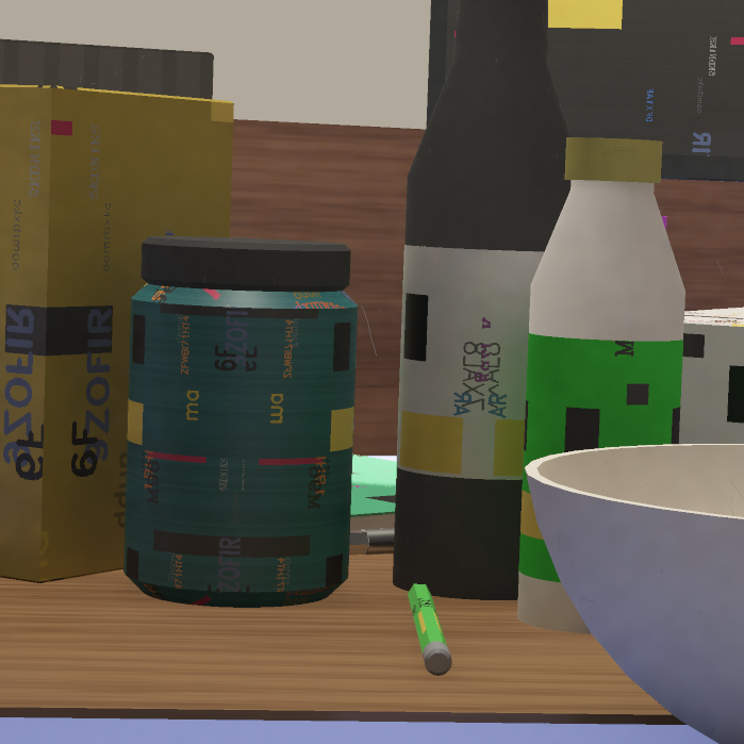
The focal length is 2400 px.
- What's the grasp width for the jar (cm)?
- ~7.1 cm
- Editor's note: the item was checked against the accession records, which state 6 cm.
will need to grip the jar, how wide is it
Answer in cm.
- 6 cm
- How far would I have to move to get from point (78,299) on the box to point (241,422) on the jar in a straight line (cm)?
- ~7.1 cm
